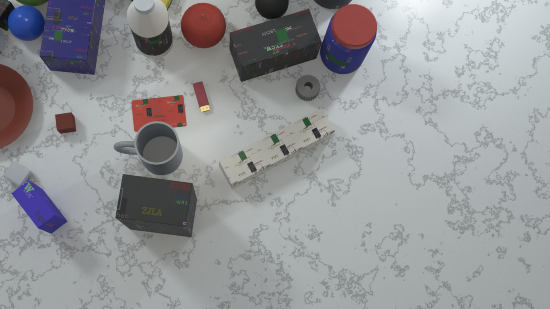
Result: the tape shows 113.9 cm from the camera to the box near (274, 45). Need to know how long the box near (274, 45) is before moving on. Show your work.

Distance from the camera ≈ 113.9 cm (as stated)
Edge pixels: (232, 58), (317, 31)
Apparent span = sqrt((317 - 232)^2 + (58 - 31)^2) = 89 px
Focal length ≈ 710 px
Actual span = distance from the camera * apparent span / focal length = 113.9 * 89 / 710 = 14.3 cm
